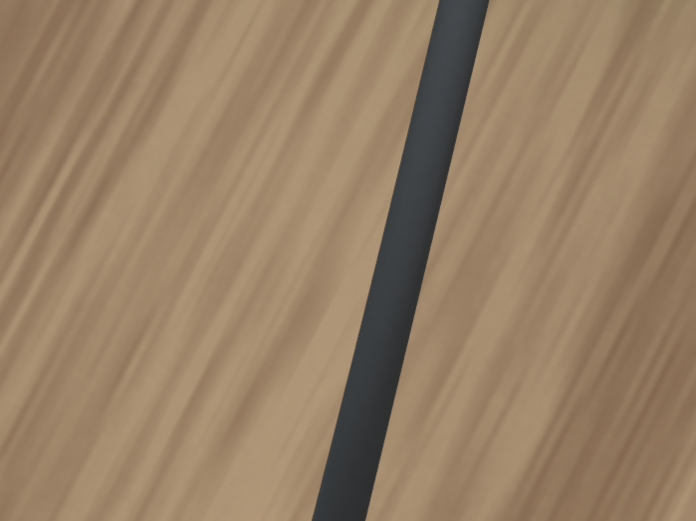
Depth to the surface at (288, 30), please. 110.6 cm
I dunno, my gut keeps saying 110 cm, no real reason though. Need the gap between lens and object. 110.6 cm
